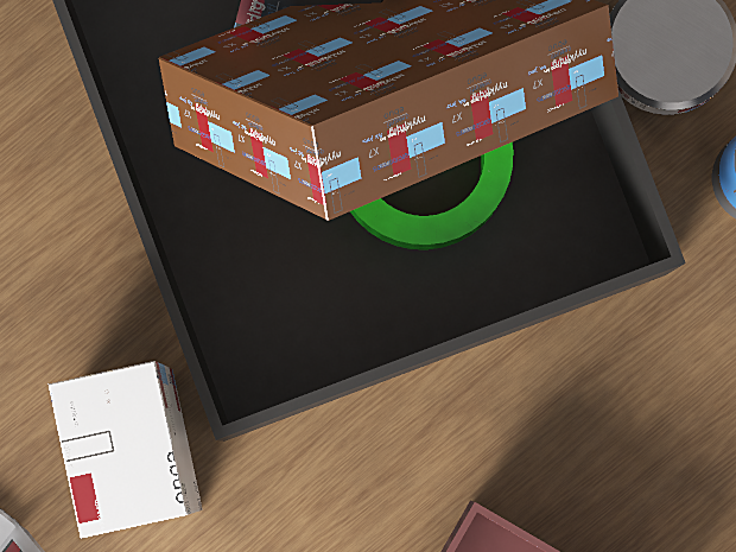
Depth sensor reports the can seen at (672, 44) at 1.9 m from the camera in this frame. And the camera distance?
1.9 m.
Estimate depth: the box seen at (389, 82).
1.69 m.
